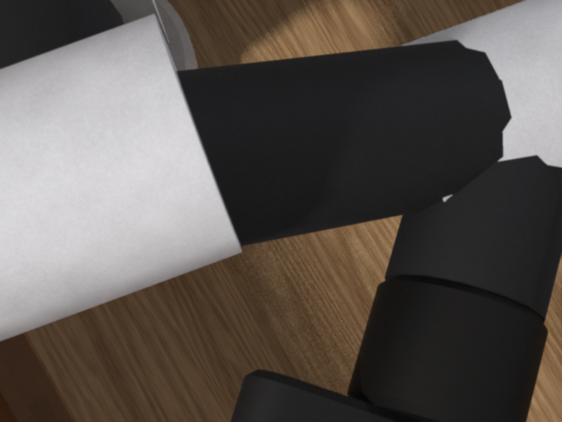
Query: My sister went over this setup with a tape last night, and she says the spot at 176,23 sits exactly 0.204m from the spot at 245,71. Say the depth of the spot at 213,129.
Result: 0.318m
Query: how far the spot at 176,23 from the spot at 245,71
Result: 0.204m
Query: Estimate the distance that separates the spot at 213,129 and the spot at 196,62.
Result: 0.24m
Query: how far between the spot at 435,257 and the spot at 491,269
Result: 0.018m
